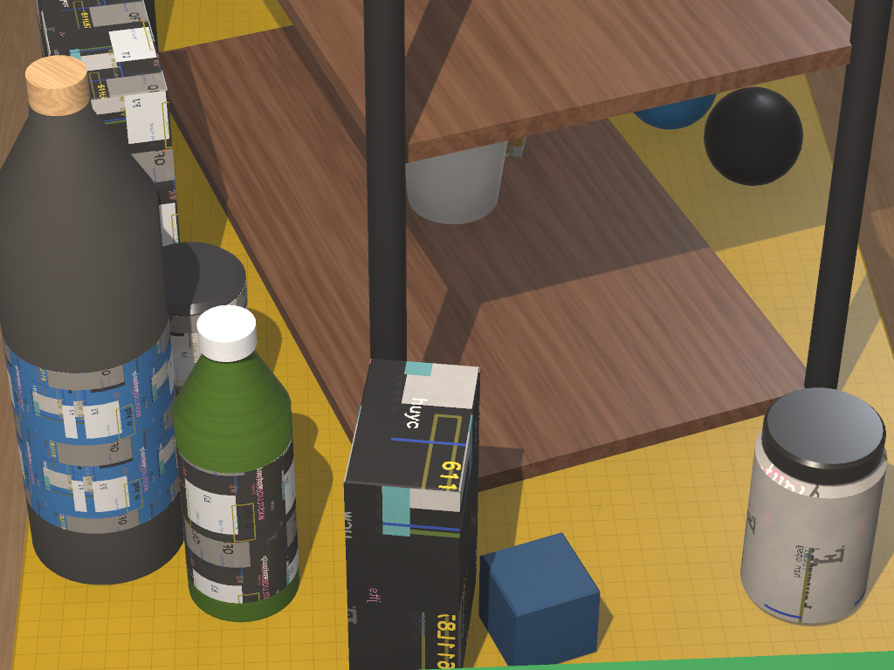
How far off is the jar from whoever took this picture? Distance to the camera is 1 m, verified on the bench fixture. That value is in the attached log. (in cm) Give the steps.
Depth = 100.0 cm (given)
So the depth is 100.0 cm.
